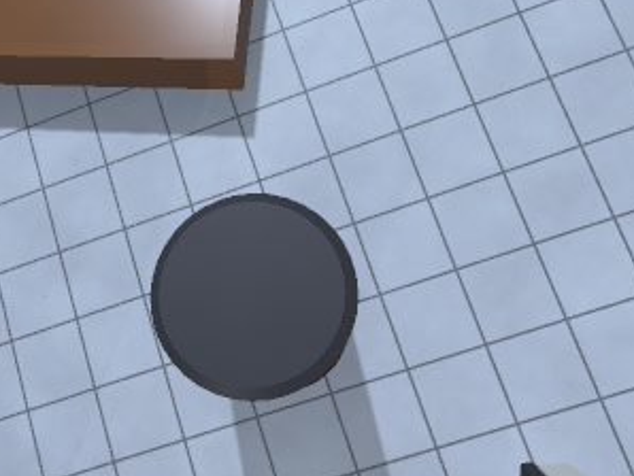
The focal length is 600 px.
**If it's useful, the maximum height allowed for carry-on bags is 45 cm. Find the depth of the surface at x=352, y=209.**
Approx. 31.4 cm

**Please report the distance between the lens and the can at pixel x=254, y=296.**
Approx. 18.2 cm

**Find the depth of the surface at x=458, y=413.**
Approx. 29 cm

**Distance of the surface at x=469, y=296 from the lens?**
Approx. 30.2 cm

